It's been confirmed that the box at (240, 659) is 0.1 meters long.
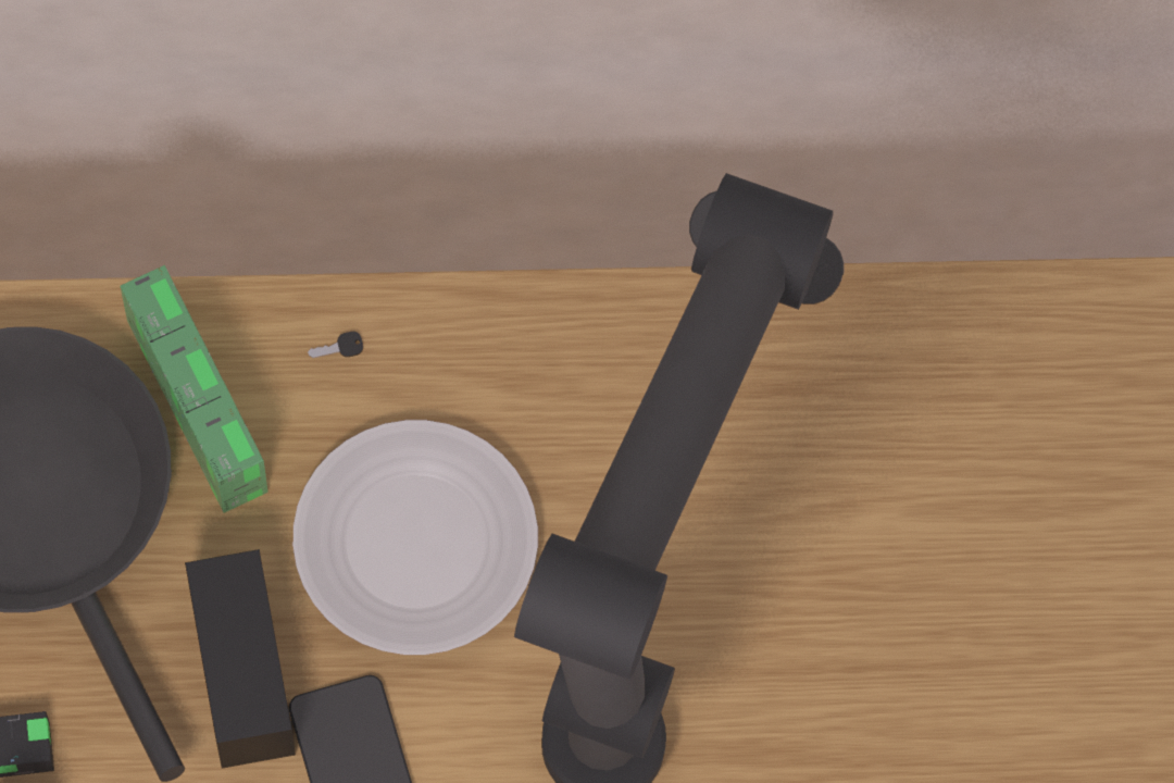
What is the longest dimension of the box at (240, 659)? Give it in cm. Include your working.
Actual size ≈ 10.0 cm (from the question)
So the length is 10.0 cm.
